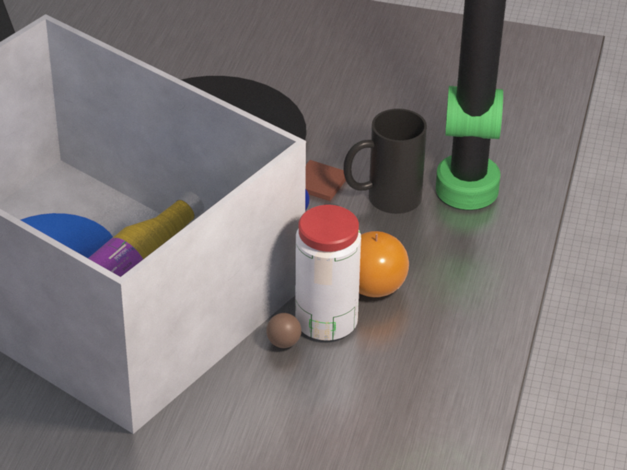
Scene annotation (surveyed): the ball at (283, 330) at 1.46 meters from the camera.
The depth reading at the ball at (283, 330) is 1.46 meters.
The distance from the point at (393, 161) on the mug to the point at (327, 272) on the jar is 0.19 meters.
